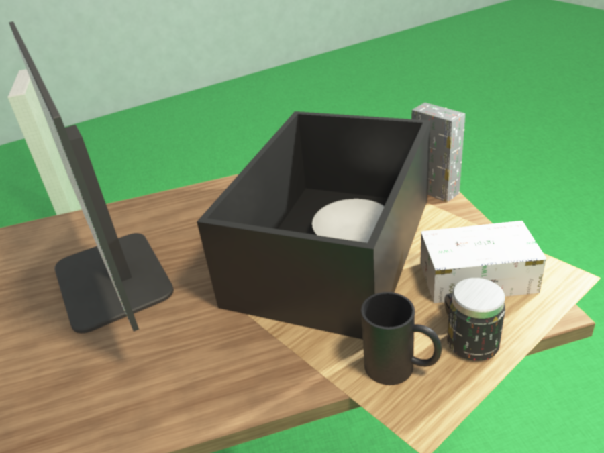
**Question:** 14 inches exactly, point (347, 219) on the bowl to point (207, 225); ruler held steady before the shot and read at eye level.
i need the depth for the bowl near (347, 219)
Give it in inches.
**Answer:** about 44 inches

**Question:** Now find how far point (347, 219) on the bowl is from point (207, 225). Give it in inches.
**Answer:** 14 inches

